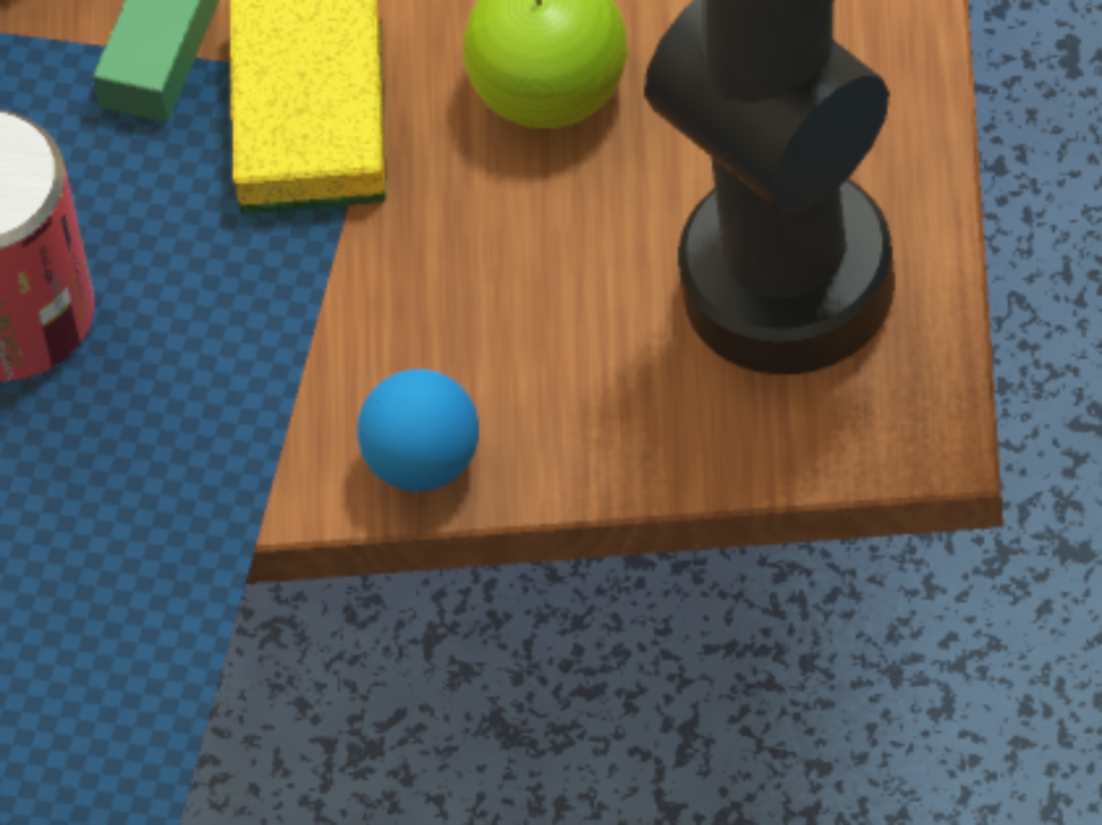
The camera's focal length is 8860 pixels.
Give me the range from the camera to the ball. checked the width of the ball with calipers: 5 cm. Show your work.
Real span ≈ 5.0 cm (your figure)
Edges: (376, 473), (461, 388)
Apparent span = √((461 - 376)² + (473 - 388)²) = 120 px
Distance from the camera = focal length · real span / apparent span = 8860 · 5.0 / 120 = 369.2 cm
